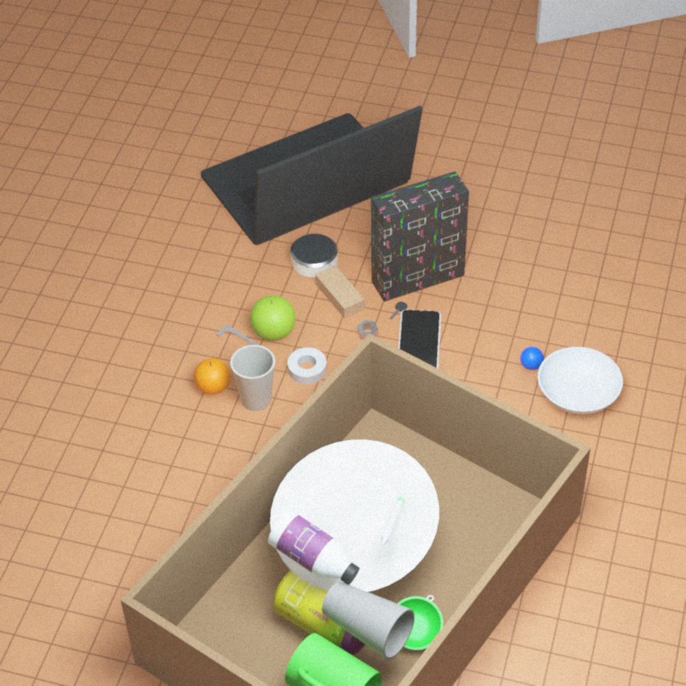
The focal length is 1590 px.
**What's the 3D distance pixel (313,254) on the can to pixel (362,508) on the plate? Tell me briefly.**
Looks like 0.61 meters.

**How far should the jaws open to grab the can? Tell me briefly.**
Approximately 0.08 meters.

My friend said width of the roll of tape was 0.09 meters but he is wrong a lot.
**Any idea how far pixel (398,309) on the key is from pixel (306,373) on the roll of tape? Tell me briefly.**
~0.22 meters

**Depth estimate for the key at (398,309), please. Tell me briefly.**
2.77 meters or so.

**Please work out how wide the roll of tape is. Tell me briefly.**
Around 0.06 meters, I'd say.

